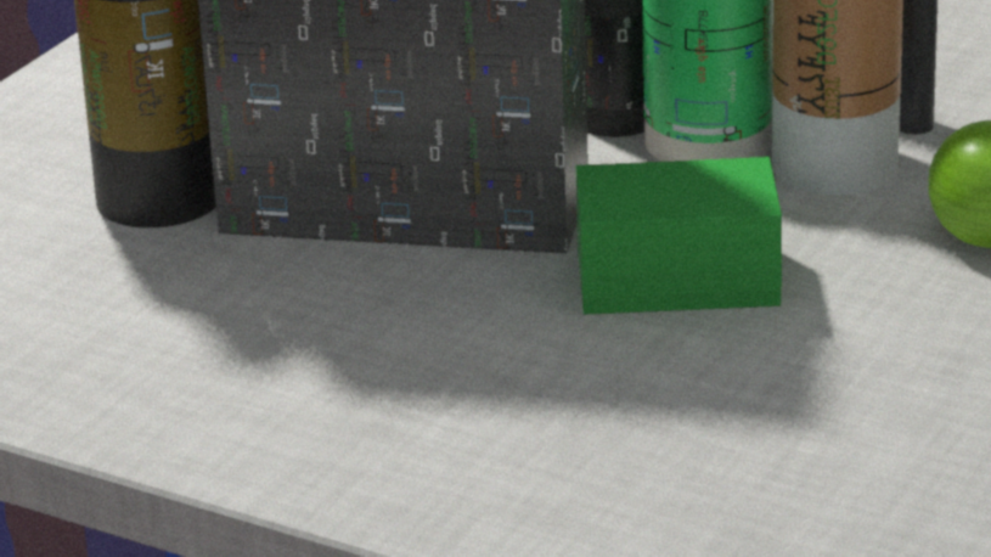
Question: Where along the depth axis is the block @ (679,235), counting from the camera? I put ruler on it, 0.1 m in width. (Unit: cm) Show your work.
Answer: True size ≈ 10.0 cm (given)
Edge pixels: (578, 239), (781, 231)
Size in pixels = √((781 - 578)² + (239 - 231)²) = 203 px
Focal length ≈ 3050 px
Distance from the camera = focal length × true size / size in pixels = 3050 × 10.0 / 203 = 150.2 cm
